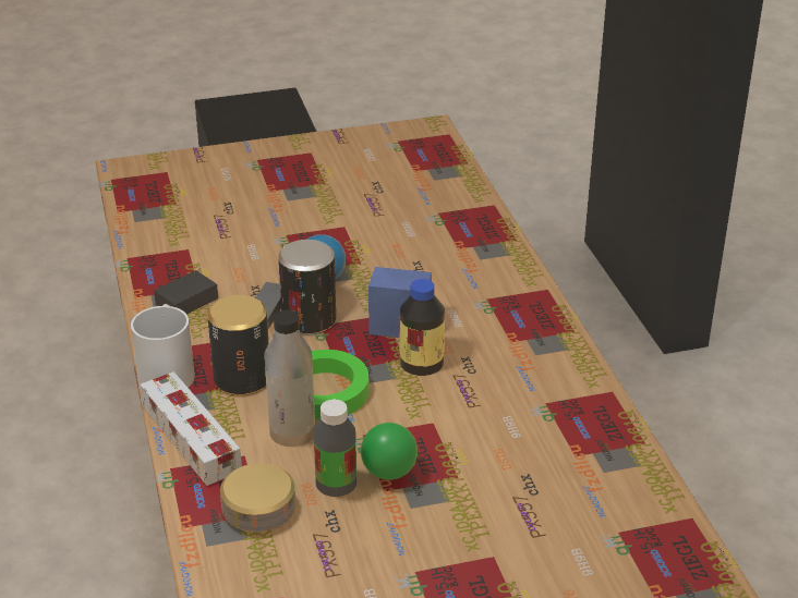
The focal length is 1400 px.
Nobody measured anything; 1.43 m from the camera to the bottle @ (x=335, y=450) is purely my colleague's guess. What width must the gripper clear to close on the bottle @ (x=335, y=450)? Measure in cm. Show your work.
Distance from the camera ~ 159.7 cm
Opposite edges: (314, 448), (355, 448)
Span in pixels = 355 - 314 = 41 px
Physical span = distance from the camera * span in pixels / focal length = 159.7 * 41 / 1400 = 4.7 cm
